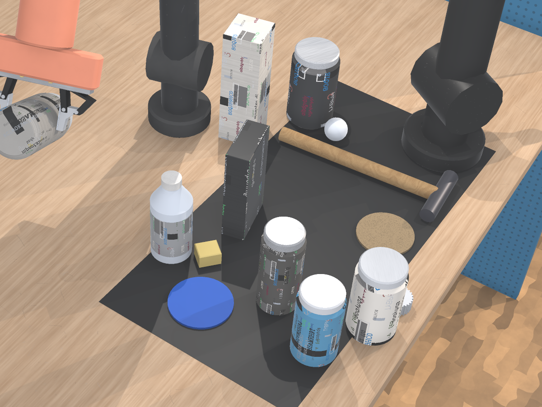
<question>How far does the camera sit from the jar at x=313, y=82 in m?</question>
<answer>Approximately 1.73 metres.</answer>
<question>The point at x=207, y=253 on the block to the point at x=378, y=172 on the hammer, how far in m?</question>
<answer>Approximately 0.35 metres.</answer>
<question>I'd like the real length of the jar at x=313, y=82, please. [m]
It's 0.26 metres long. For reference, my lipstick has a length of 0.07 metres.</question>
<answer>0.26 metres.</answer>
